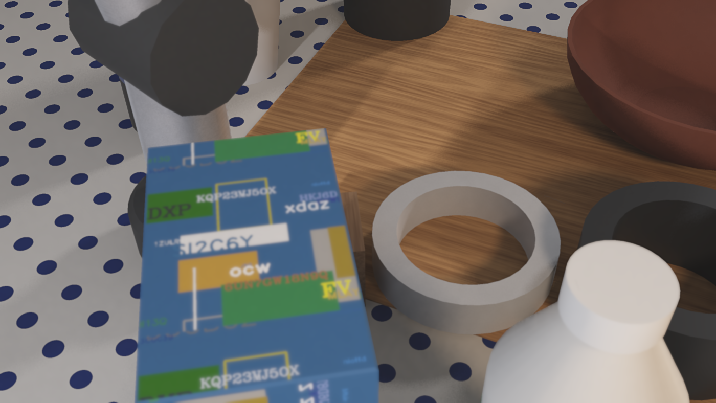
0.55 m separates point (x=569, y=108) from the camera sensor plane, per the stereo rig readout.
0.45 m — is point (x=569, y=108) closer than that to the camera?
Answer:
no
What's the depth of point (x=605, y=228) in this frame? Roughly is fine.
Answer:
0.4 m
